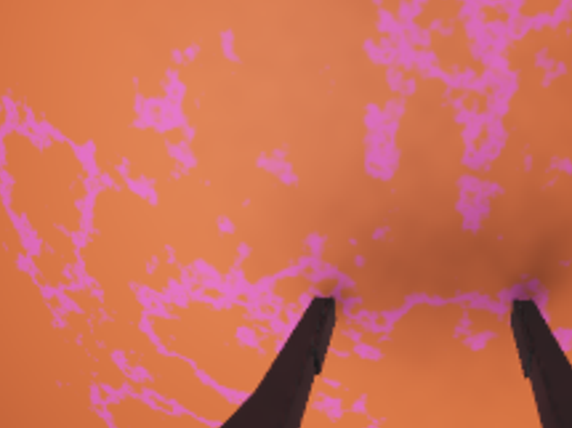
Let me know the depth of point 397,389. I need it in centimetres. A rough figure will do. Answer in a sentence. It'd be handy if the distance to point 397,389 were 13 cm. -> Relative to the camera, point 397,389 sits at a depth of 19 cm.
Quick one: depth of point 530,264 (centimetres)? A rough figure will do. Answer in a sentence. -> The range from the camera to point 530,264 is 16 cm.
